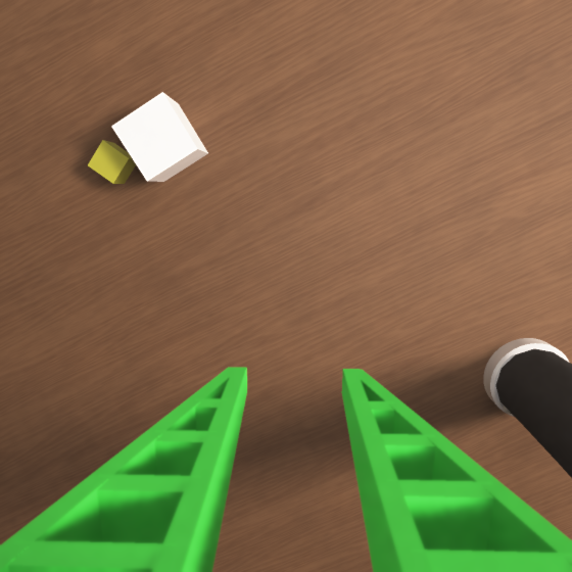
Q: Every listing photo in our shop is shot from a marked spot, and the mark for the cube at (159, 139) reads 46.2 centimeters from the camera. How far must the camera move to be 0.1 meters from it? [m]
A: That would be 0.362 meters.
